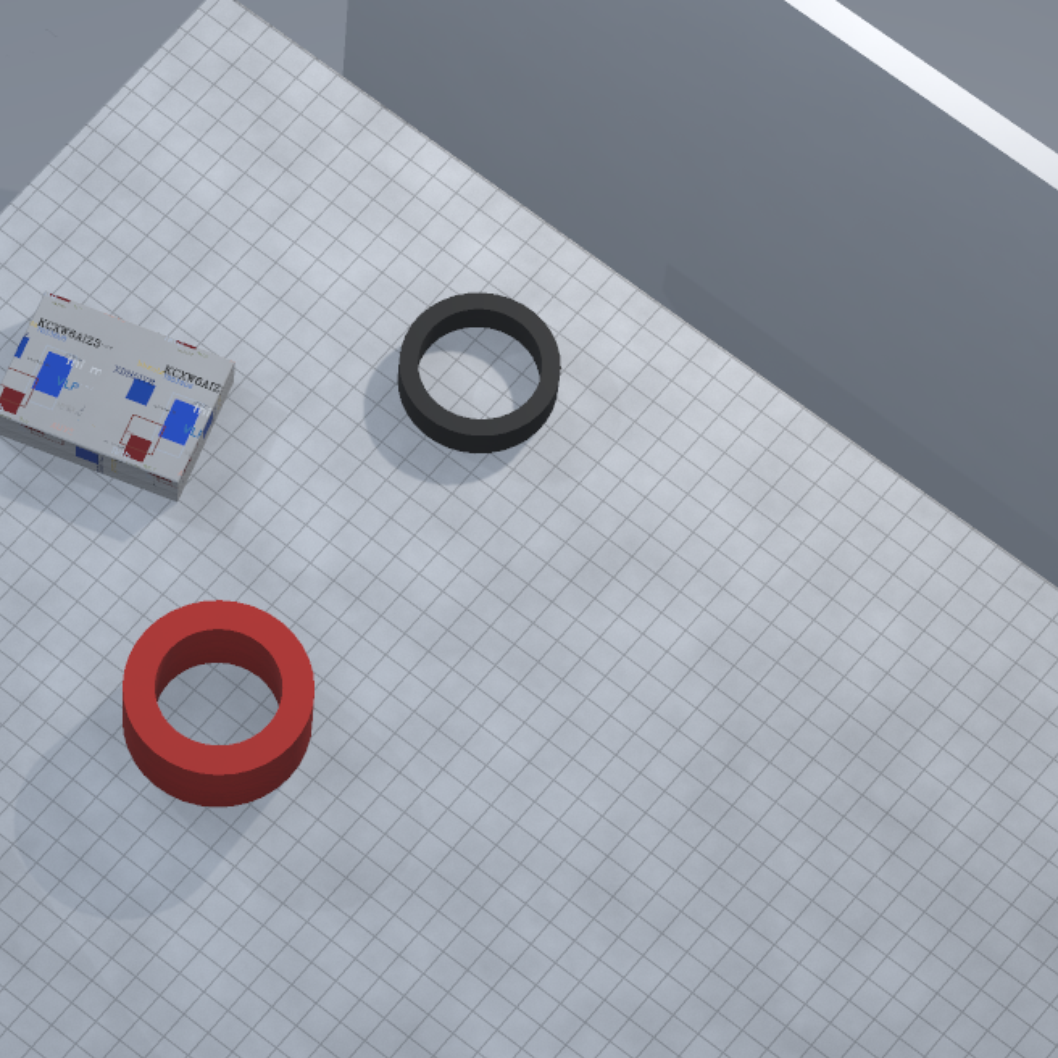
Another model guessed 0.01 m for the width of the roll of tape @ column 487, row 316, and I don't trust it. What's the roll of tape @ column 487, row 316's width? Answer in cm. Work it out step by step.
Distance from the camera: about 386.9 cm
Opposite edges: (399, 372), (560, 372)
Size in the image = 560 - 399 = 161 px
Focal length: about 6330 px
Real size = distance from the camera * size in the image / focal length = 386.9 * 161 / 6330 = 9.8 cm
